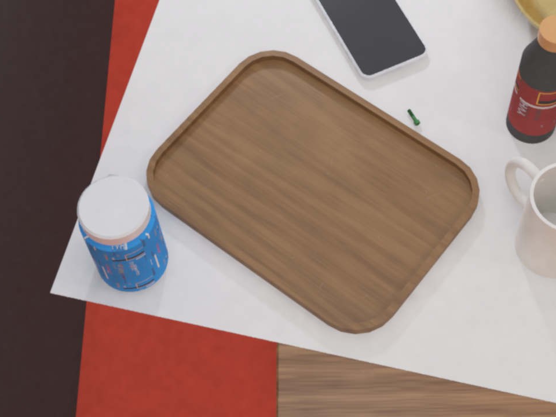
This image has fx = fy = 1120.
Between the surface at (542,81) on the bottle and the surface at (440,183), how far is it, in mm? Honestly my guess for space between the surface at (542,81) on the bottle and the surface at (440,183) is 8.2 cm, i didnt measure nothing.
Roughly 139 millimeters.
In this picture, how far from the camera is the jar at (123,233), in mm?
Roughly 925 millimeters.
